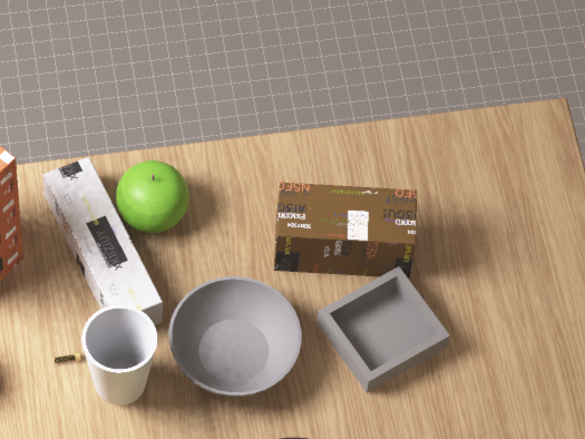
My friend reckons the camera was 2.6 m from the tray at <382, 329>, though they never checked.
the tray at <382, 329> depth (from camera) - 2.56 m
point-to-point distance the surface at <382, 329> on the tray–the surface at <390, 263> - 0.06 m
